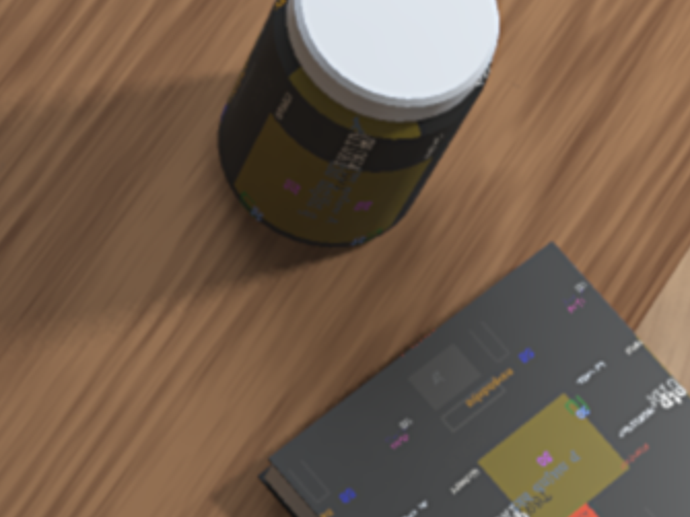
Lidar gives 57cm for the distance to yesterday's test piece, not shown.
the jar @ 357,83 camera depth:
130cm
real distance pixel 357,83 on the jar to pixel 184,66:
13cm
